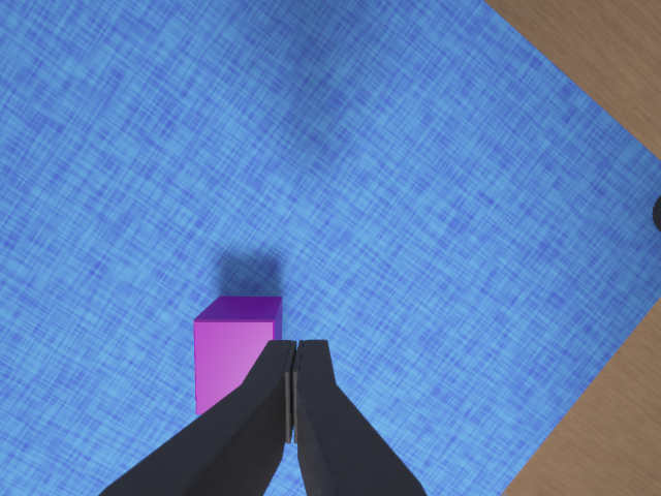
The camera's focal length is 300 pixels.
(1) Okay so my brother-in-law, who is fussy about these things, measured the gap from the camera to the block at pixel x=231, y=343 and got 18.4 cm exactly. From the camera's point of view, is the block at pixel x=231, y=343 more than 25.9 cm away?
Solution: no
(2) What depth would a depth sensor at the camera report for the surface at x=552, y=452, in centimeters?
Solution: 128.1 cm
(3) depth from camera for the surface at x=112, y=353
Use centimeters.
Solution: 23.4 cm
